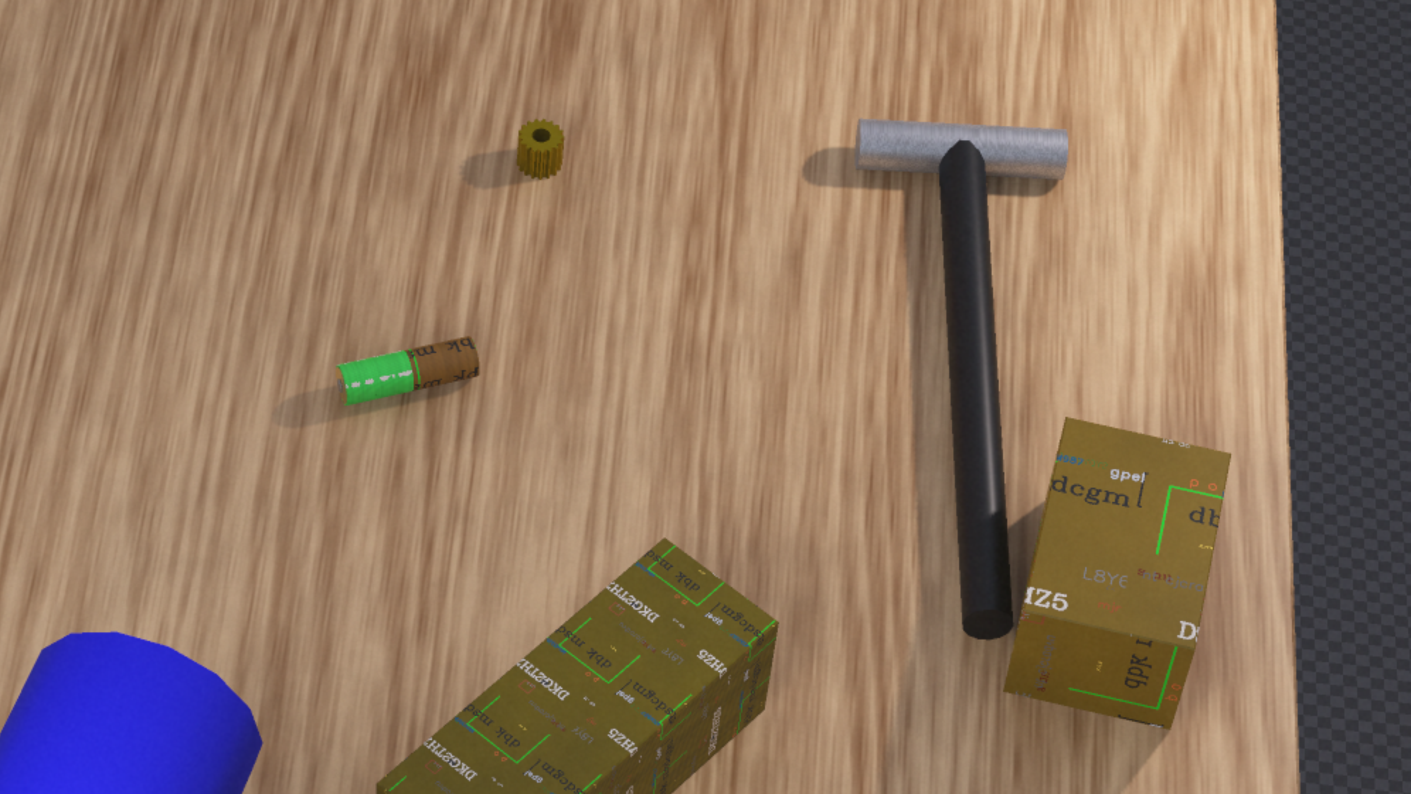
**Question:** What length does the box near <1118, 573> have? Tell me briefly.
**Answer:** The longest visible dimension of the box near <1118, 573> is 0.14 m.

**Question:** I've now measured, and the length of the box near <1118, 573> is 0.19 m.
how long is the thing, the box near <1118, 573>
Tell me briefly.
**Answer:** The overall length of the box near <1118, 573> works out to 0.19 m.

